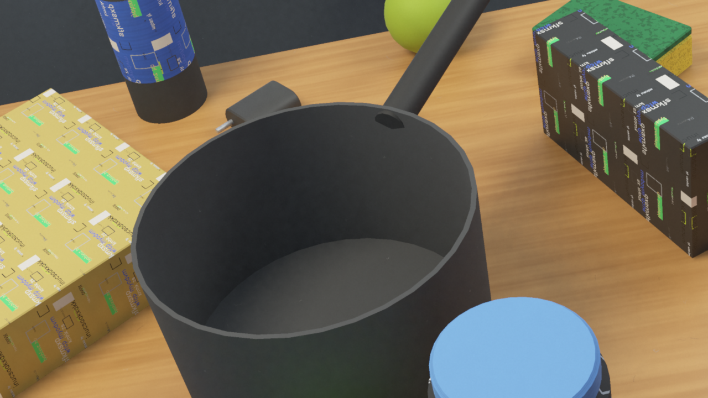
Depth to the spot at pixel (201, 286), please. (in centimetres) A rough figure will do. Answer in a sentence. It's about 81 cm away.
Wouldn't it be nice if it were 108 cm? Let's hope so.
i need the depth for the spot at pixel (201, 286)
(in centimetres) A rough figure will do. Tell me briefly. Estimated at 81 cm.
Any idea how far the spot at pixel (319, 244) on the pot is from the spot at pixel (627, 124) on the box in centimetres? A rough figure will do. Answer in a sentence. It comes to 22 cm.
